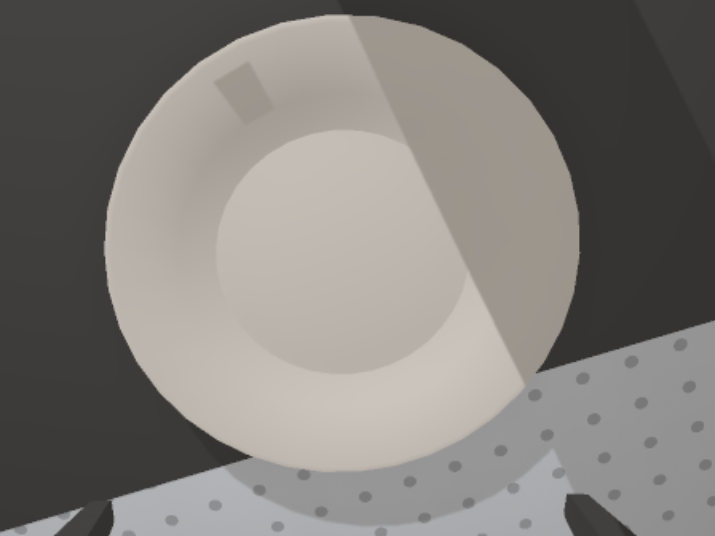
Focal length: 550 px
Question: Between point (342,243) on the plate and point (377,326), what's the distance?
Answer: ~52 mm.

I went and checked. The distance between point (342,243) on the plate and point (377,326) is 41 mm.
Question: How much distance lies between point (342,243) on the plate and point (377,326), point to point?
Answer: 41 mm.

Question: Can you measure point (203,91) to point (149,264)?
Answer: ~71 mm.

